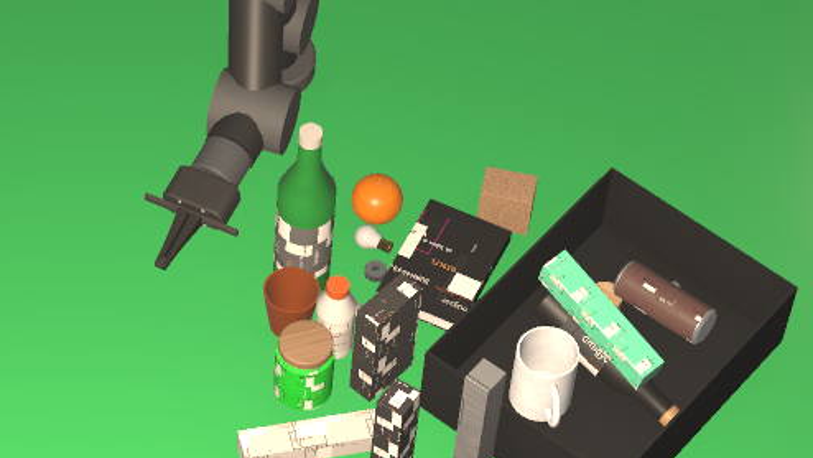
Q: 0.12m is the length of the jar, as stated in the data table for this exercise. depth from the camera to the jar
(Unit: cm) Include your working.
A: Real size ~ 12.0 cm (as stated)
Edges: (301, 409), (307, 320)
Size in pixels = sqrt((307 - 301)**2 + (409 - 320)**2) = 89 px
Focal length ~ 3050 px
Distance from the camera = focal length * real size / size in pixels = 3050 * 12.0 / 89 = 411.2 cm
